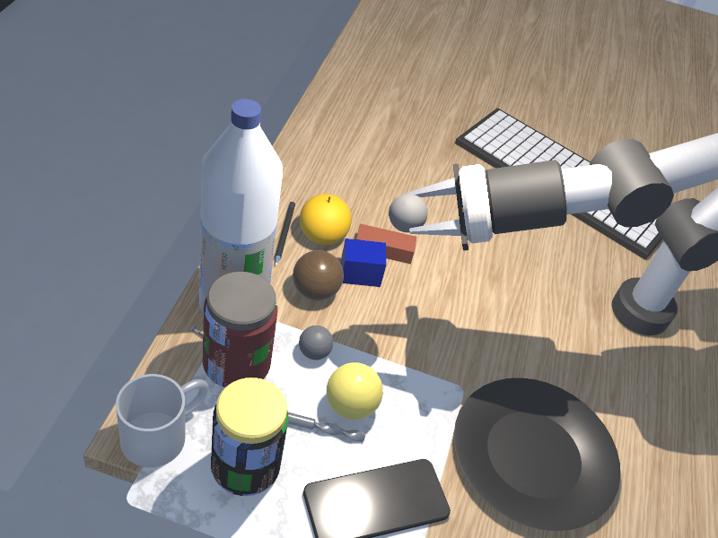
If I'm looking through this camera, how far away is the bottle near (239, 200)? 0.86 m.
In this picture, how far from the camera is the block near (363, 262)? 1.071 m.
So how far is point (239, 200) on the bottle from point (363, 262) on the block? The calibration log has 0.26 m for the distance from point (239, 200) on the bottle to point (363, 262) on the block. 0.26 m.
